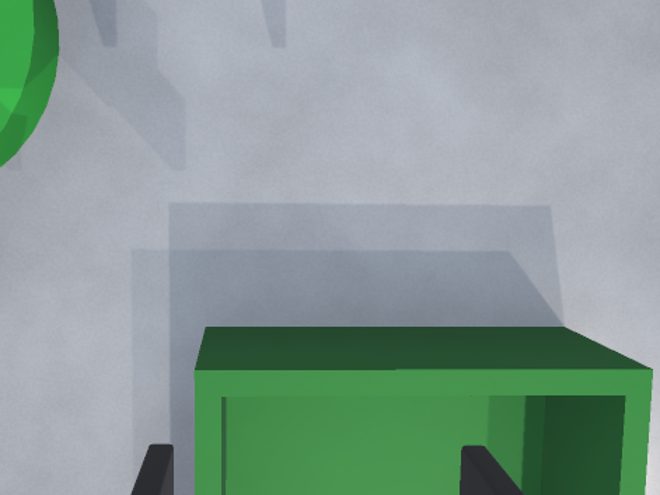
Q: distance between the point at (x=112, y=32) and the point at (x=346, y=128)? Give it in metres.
0.077 m.

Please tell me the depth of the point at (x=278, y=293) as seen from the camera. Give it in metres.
0.209 m.

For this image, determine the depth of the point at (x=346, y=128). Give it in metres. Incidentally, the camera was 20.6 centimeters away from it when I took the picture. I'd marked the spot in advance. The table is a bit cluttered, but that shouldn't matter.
0.206 m.

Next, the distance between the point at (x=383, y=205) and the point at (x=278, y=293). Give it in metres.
0.043 m.

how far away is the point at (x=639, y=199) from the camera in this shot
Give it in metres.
0.221 m.

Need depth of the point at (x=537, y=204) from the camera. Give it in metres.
0.217 m.

